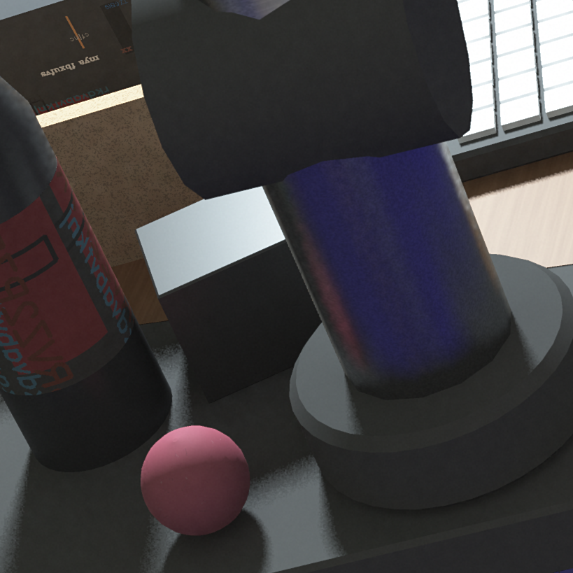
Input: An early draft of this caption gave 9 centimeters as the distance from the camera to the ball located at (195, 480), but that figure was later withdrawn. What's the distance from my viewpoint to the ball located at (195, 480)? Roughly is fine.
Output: 87 centimeters
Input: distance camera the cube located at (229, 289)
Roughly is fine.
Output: 93 centimeters
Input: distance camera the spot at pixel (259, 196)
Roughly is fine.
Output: 96 centimeters
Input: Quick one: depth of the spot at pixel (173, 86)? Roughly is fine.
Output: 78 centimeters
